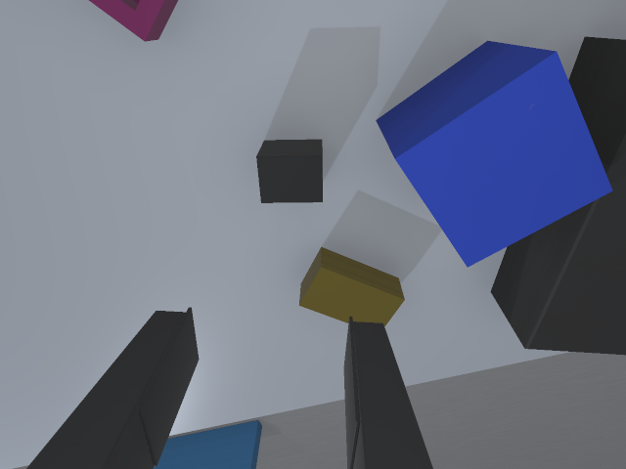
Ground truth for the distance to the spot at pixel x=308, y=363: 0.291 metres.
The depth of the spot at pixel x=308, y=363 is 0.291 metres.
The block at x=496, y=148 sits 0.143 metres from the camera.
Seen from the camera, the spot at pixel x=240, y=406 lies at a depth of 0.318 metres.
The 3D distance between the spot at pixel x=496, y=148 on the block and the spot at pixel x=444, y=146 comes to 0.019 metres.
